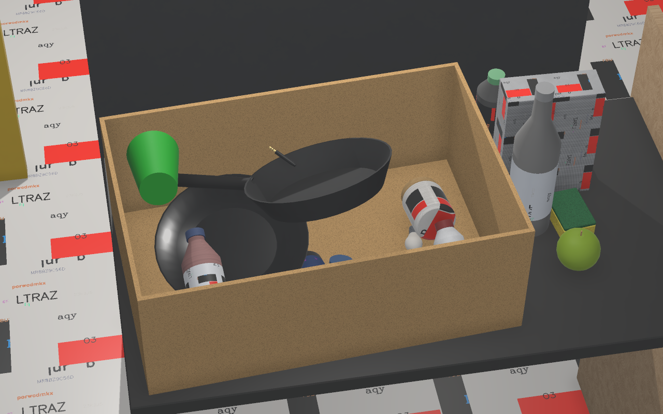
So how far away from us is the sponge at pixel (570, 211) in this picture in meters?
2.6 m
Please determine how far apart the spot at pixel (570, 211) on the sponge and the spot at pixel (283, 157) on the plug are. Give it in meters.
0.5 m
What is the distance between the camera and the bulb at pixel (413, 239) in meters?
2.6 m
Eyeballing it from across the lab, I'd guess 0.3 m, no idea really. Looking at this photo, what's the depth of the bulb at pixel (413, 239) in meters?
2.6 m
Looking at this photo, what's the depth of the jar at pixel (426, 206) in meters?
2.6 m
